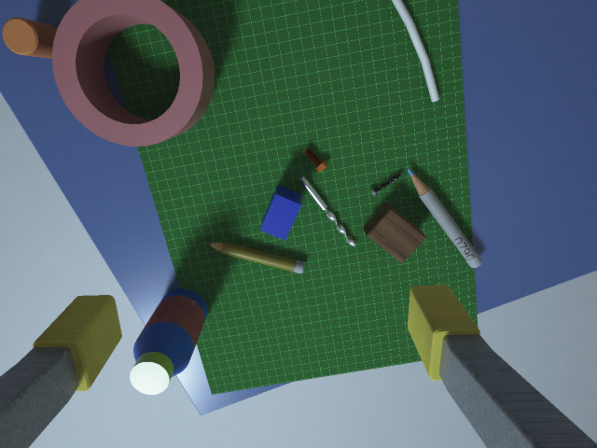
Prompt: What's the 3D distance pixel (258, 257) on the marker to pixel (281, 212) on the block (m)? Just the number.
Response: 0.062

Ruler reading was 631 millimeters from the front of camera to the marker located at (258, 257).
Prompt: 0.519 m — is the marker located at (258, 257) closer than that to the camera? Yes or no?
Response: no

